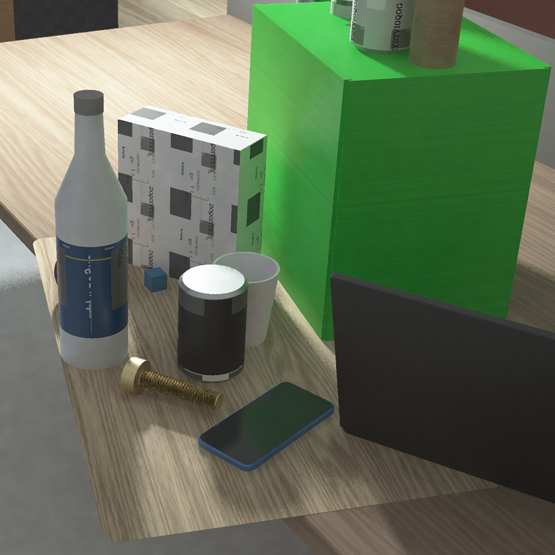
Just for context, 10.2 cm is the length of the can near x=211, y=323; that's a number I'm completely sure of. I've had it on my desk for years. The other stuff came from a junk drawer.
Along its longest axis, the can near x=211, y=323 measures 10.2 cm.
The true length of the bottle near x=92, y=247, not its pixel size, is 24.7 cm.
